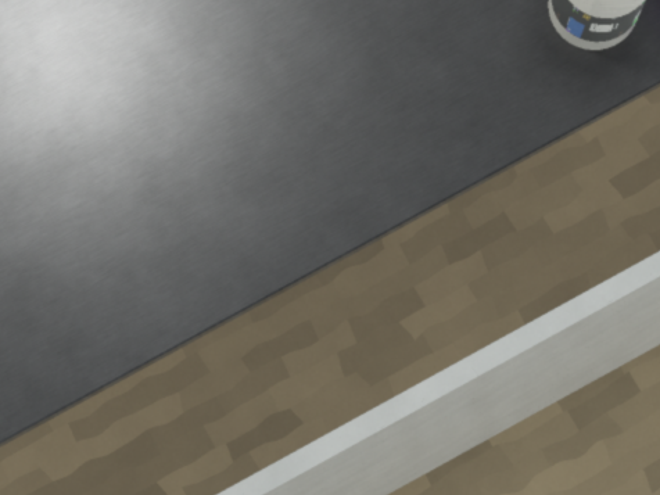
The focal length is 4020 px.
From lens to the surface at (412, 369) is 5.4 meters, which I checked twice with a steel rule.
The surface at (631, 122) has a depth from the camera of 5.5 meters.
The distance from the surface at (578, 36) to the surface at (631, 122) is 0.9 meters.
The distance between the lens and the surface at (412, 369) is 5.4 meters.
